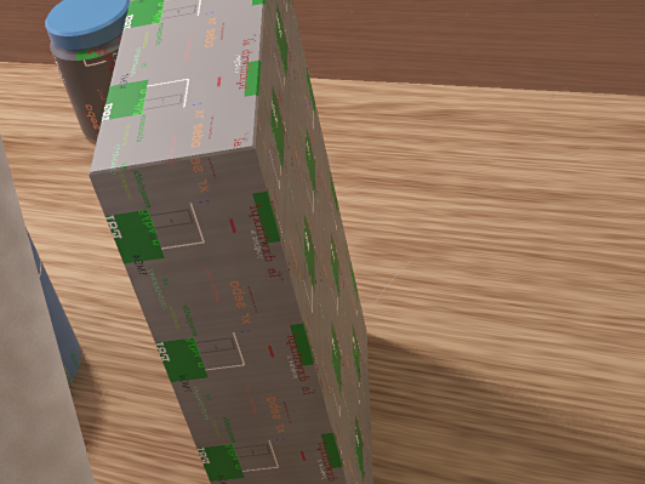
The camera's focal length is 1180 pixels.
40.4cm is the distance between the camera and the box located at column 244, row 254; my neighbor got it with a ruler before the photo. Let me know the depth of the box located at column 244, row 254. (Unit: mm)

404

